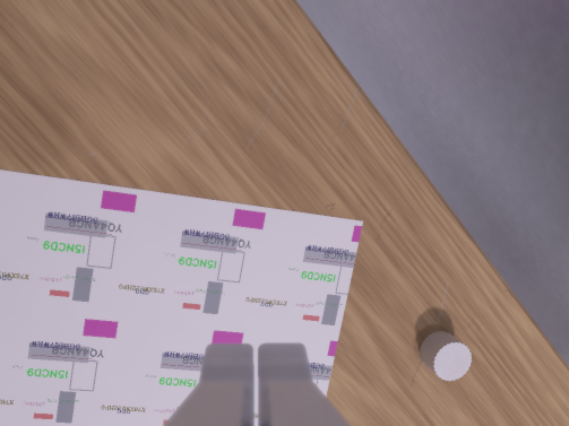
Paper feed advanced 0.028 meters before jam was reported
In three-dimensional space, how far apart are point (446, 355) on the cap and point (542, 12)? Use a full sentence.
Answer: As the crow flies, point (446, 355) on the cap to point (542, 12) is 0.831 meters.
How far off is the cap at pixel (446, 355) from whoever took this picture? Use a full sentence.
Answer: The depth of the cap at pixel (446, 355) is 0.272 meters.
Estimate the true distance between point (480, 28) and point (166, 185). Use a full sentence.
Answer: A string stretched from point (480, 28) to point (166, 185) would measure 0.81 meters.
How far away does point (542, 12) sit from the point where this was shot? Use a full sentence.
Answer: Point (542, 12) sits 0.95 meters from the camera.
